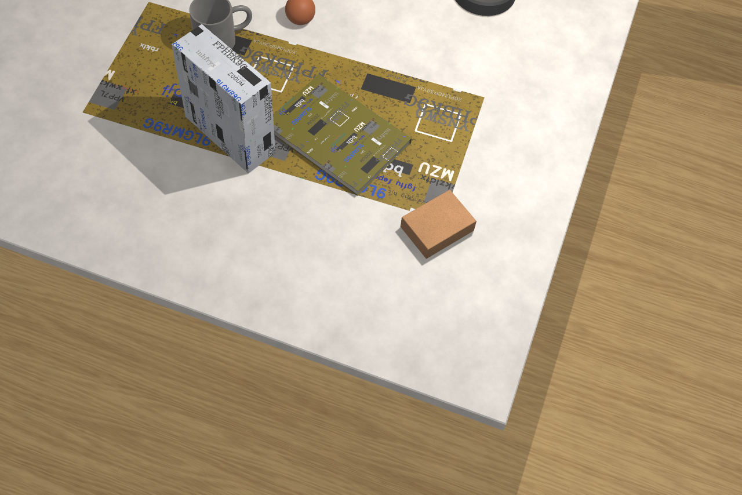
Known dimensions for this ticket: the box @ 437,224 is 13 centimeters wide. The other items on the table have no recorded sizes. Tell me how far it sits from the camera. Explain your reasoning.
Actual span = 13.0 cm, as given
Edge pixels: (411, 239), (464, 207)
Apparent span = √((464 - 411)² + (239 - 207)²) = 62 px
Focal length ≈ 970 px
Depth = focal length × actual span / apparent span = 970 × 13.0 / 62 = 203.4 cm
